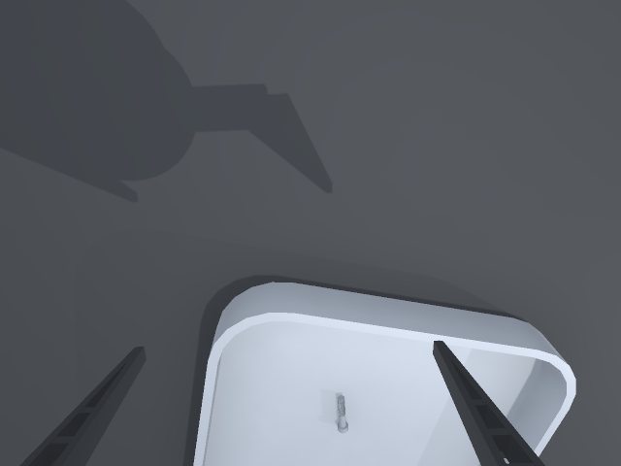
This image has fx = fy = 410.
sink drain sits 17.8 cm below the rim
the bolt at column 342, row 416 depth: 28.7 cm
